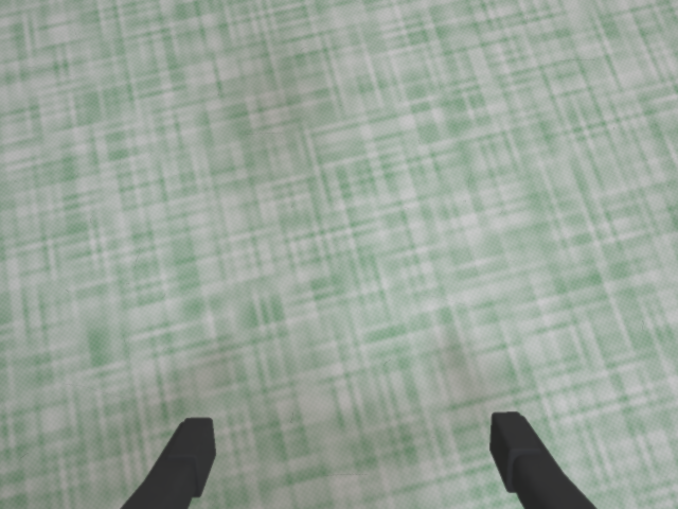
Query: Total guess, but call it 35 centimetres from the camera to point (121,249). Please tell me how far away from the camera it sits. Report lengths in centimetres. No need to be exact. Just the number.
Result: 27
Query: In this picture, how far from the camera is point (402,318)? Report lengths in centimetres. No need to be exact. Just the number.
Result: 26
